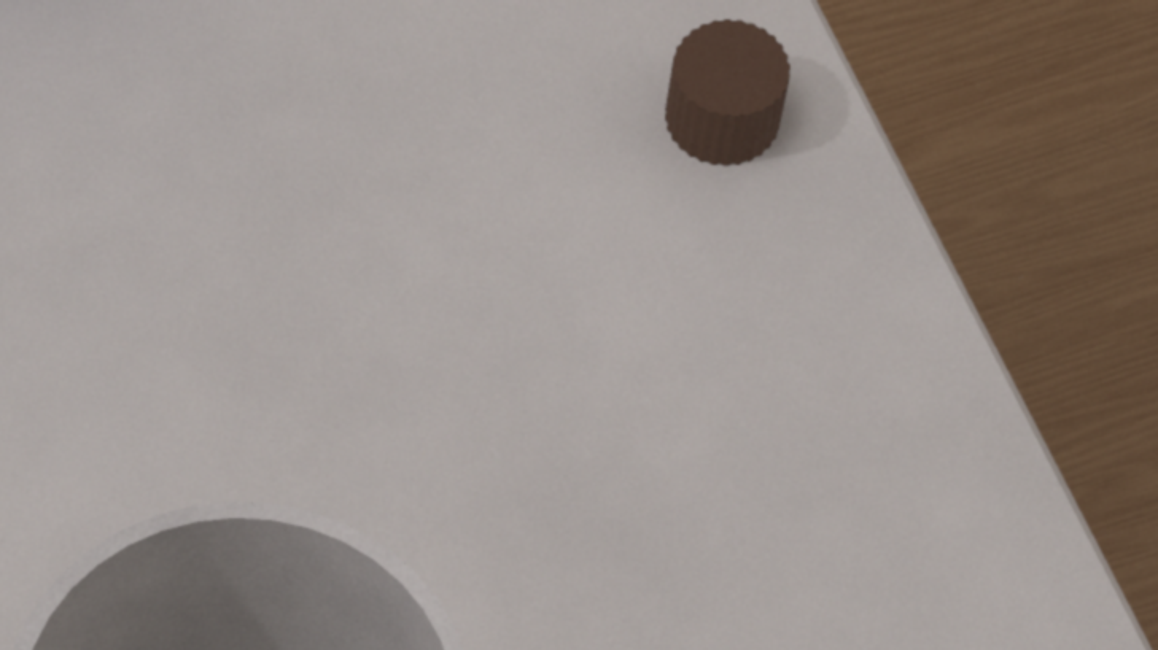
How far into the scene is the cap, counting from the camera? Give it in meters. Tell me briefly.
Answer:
The camera is 0.725 m from the cap.
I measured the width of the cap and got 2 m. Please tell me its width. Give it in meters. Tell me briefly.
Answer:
That 2 m doesn't fit this picture. I'd estimate 0.023 m.
